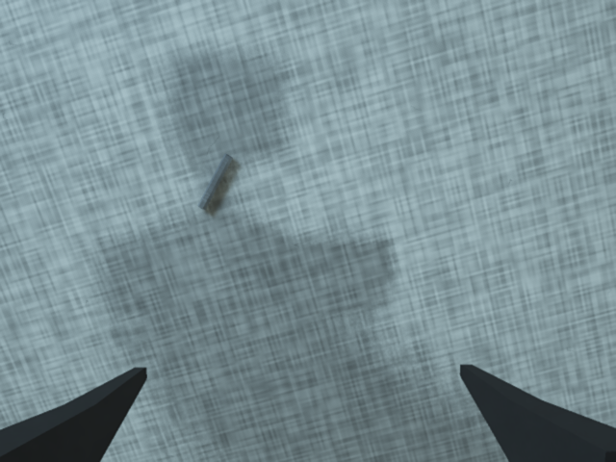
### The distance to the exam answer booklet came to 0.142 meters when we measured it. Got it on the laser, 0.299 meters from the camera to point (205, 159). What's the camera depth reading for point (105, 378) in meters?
around 0.327 meters

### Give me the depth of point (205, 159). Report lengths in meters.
0.299 meters

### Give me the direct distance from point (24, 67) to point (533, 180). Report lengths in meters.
around 0.399 meters

